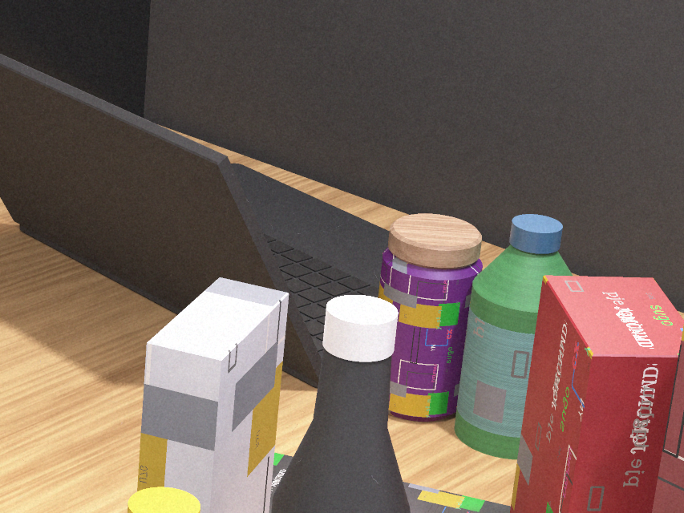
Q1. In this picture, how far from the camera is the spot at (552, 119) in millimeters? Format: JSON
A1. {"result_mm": 1555}

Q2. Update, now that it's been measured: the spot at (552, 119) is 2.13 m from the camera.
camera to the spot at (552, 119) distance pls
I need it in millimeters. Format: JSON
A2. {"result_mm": 2130}

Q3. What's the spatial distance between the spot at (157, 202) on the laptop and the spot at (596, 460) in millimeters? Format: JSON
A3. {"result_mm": 533}

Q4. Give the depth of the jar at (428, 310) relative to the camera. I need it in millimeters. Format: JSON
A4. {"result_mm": 1758}

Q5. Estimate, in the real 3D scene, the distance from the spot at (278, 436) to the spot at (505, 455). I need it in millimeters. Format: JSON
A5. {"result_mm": 186}

